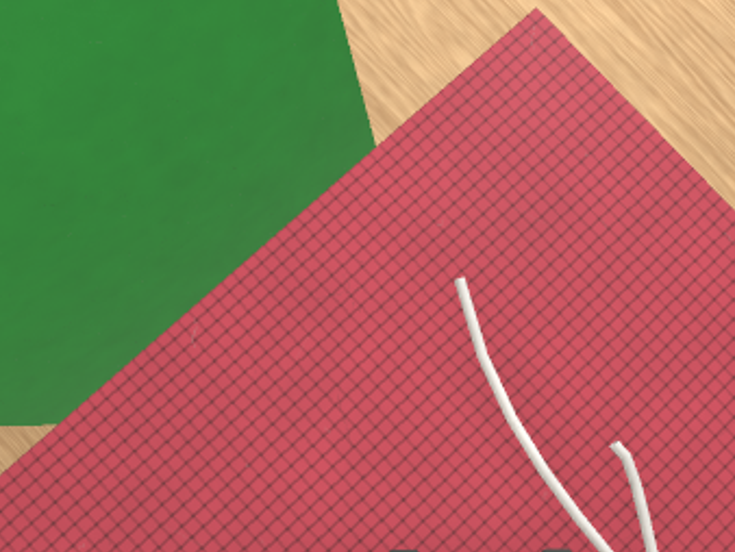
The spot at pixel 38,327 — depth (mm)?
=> The distance from the camera to the spot at pixel 38,327 is 804 millimetres.
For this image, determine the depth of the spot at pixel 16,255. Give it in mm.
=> The depth of the spot at pixel 16,255 is 691 millimetres.
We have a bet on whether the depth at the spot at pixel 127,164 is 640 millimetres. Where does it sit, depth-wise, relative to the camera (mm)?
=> The camera is separated from the spot at pixel 127,164 by 702 millimetres.
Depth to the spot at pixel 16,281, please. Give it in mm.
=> Measured from the camera, the spot at pixel 16,281 is 720 millimetres away.
